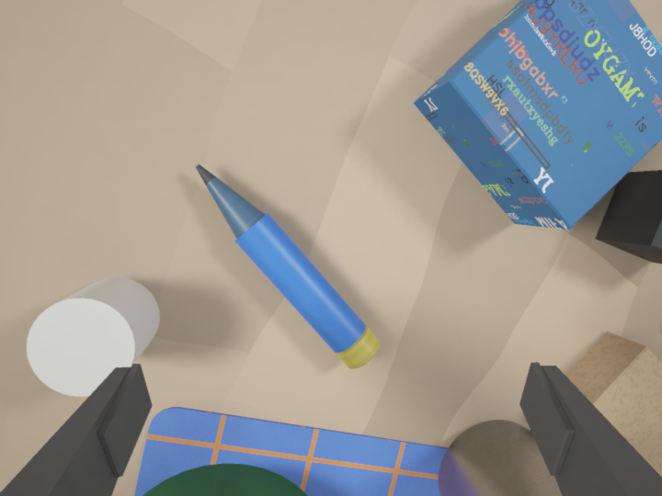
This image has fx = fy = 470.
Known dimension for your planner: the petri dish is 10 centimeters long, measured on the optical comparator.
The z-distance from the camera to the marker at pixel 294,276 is 19.1 centimeters.
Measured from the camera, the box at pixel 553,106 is 17.5 centimeters away.
